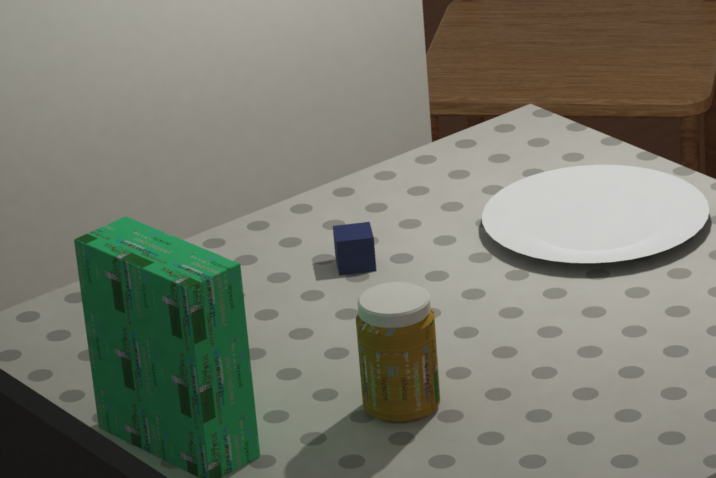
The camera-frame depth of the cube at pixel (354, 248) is 2.82 meters.
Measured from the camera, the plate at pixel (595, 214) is 2.91 meters away.
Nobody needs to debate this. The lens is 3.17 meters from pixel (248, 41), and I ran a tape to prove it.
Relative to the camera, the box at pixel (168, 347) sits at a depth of 2.45 meters.
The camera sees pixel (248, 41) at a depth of 3.17 meters.
